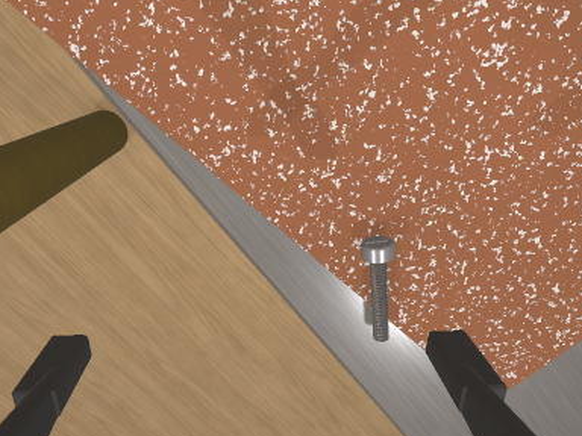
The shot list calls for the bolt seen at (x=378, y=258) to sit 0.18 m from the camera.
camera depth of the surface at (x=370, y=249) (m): 0.152
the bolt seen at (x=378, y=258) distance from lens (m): 0.151
